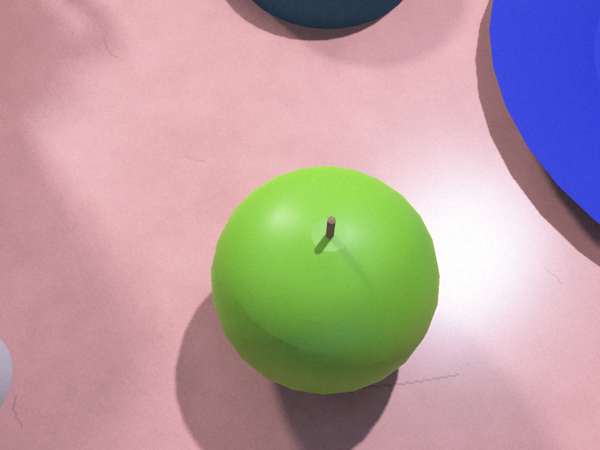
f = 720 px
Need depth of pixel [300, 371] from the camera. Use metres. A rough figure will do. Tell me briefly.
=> Measured from the camera, pixel [300, 371] is 0.23 meters away.
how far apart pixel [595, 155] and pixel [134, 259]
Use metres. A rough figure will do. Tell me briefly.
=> Measured in 3D, the distance from pixel [595, 155] to pixel [134, 259] is 0.2 meters.
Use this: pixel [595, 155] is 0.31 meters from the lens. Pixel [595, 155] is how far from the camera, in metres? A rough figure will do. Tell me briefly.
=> Pixel [595, 155] is at a depth of 0.31 meters.
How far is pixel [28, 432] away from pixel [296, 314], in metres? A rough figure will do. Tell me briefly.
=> Straight-line distance, pixel [28, 432] to pixel [296, 314]: 0.12 meters.
